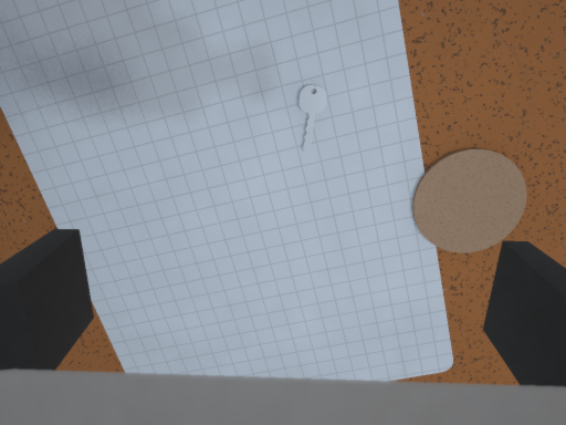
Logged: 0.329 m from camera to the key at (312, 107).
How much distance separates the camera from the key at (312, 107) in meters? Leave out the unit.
0.329
